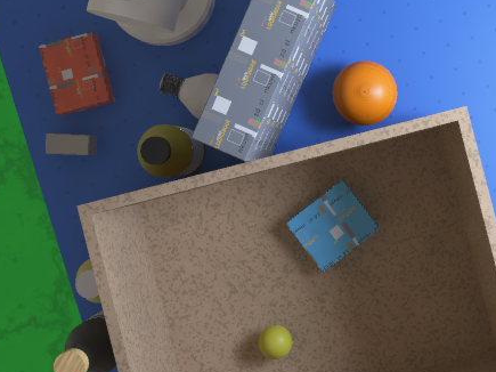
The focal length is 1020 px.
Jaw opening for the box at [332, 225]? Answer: 3.3 inches
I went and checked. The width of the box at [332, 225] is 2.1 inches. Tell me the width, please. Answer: 2.1 inches
